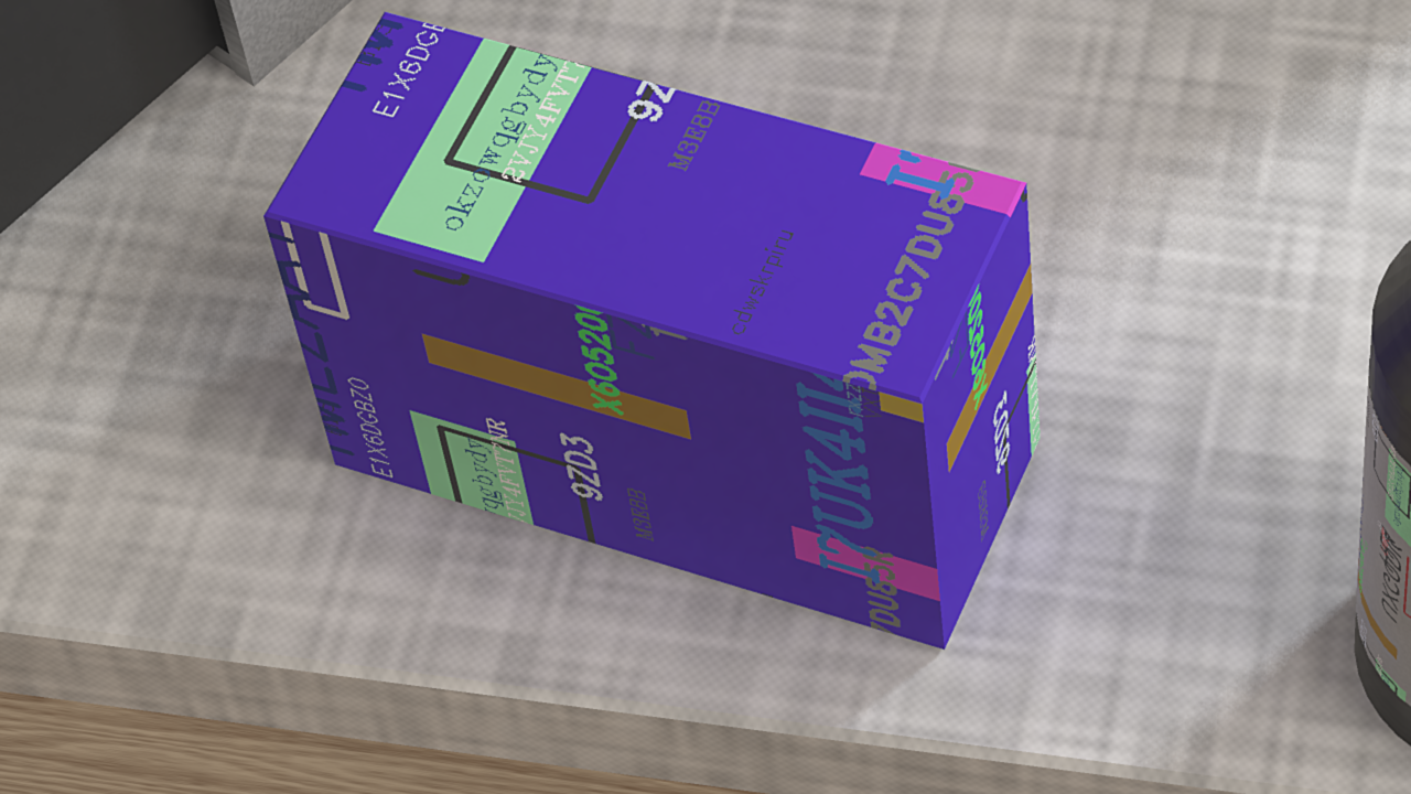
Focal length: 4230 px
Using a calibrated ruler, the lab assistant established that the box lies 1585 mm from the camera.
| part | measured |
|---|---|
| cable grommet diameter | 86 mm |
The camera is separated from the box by 1585 mm.
